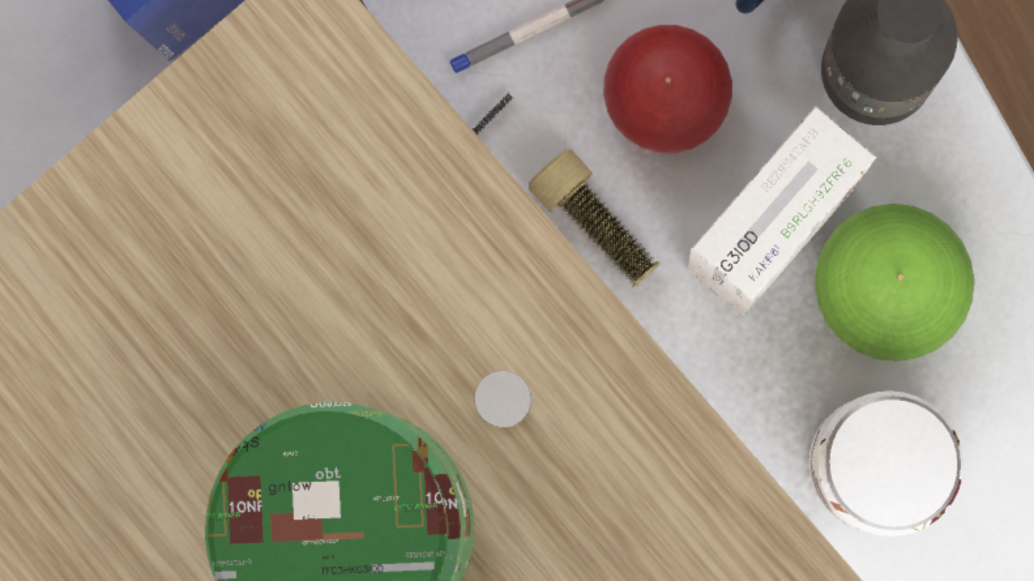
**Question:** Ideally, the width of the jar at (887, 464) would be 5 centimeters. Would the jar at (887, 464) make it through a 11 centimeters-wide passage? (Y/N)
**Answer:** Y

